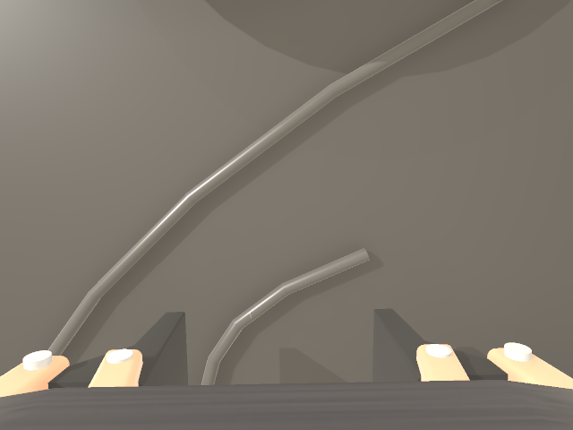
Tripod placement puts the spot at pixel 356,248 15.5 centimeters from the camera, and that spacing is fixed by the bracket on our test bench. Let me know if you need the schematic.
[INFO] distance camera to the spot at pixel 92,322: 15.5 centimeters
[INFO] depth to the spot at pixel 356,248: 15.5 centimeters
